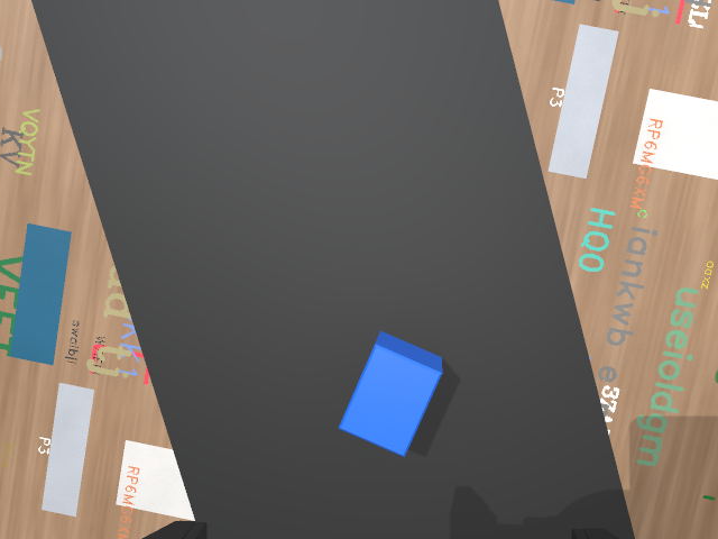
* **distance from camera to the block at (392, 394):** 13 in
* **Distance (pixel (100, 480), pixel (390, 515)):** 6 in
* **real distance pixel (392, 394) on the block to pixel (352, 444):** 2 in
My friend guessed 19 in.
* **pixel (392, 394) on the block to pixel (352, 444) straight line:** 2 in
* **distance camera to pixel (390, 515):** 14 in
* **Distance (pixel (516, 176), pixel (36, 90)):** 9 in
